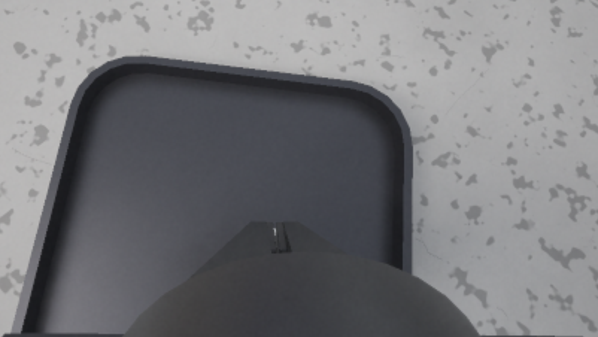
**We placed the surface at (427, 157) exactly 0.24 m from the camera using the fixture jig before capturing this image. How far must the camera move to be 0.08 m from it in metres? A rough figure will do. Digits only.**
0.16

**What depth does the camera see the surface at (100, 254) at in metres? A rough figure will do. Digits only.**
0.2

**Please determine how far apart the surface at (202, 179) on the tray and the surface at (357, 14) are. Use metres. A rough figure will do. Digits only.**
0.15

